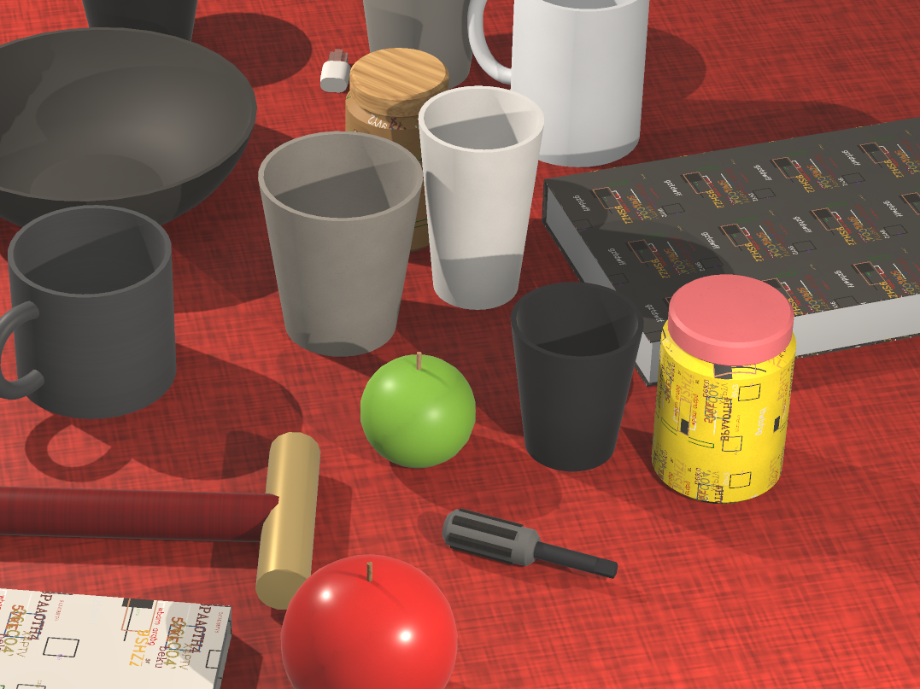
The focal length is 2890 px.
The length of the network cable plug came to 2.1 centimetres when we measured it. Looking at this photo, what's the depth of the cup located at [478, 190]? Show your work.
True span ≈ 12.7 cm
Opposite edges: (481, 86), (481, 309)
Span in pixels = 309 − 86 = 223 px
Depth = focal length × true span ÷ span in pixels = 2890 × 12.7 ÷ 223 = 164.6 cm
